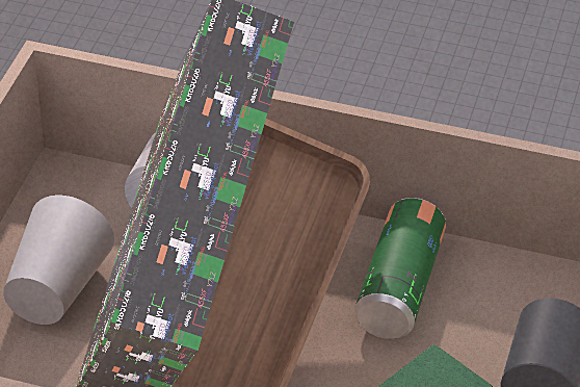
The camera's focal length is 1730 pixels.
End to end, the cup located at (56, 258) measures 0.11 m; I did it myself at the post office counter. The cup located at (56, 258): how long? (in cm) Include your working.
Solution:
Actual span ≈ 11.0 cm, as given
No estimate is needed, so the answer is 11.0 cm.
